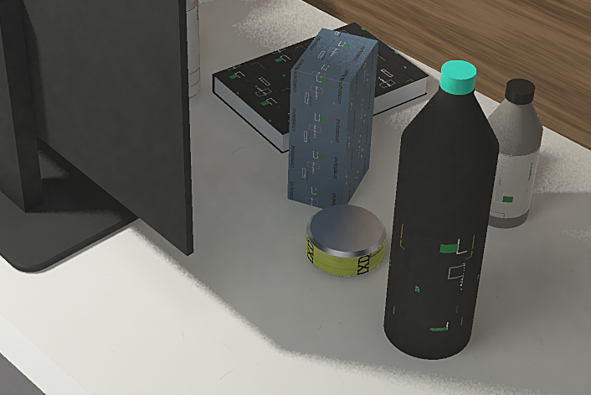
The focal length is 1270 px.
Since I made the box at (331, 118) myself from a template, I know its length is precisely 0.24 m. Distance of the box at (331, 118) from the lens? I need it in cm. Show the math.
Actual size = 24.0 cm (as stated)
Edges: (323, 208), (336, 31)
Apparent size = √((336 − 323)² + (208 − 31)²) = 177 px
Depth = focal length × actual size / apparent size = 1270 × 24.0 / 177 = 172.2 cm
